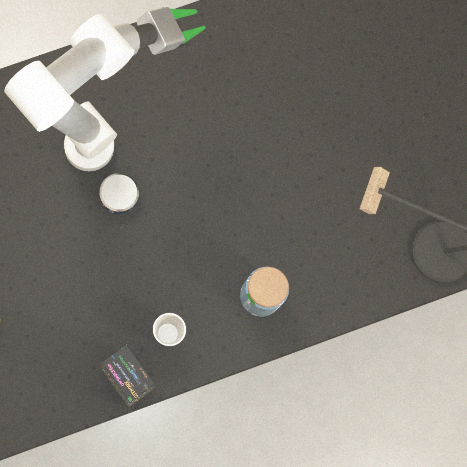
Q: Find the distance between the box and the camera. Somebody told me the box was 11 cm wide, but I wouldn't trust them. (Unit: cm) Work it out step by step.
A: Physical size ≈ 6.9 cm
Opposite edges: (113, 385), (141, 365)
Size in pixels = √((141 − 113)² + (385 − 365)²) = 34 px
Focal length ≈ 1260 px
Distance from the camera = focal length × physical size ÷ size in pixels = 1260 × 6.9 ÷ 34 = 255.7 cm
